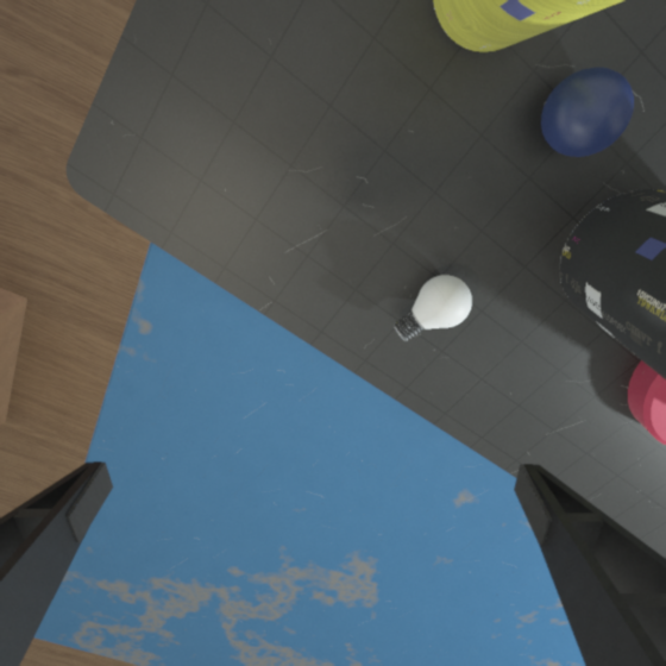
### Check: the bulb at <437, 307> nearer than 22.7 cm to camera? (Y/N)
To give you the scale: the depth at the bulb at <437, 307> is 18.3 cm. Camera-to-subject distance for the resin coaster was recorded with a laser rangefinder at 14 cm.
Y

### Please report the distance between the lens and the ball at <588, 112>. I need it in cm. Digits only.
14.4

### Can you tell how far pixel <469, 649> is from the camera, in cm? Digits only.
33.5

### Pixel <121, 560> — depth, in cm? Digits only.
29.5

